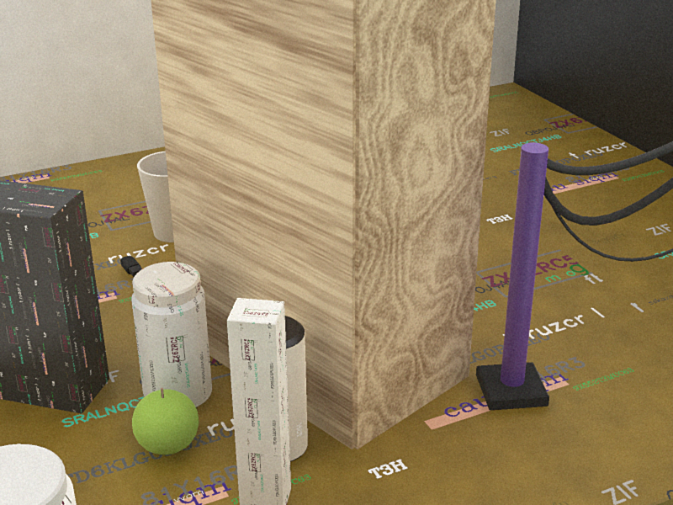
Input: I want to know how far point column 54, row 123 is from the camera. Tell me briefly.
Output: The distance between the lens and point column 54, row 123 is 148 centimetres.
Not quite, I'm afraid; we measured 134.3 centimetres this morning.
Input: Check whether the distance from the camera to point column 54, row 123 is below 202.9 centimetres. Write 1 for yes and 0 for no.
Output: 1
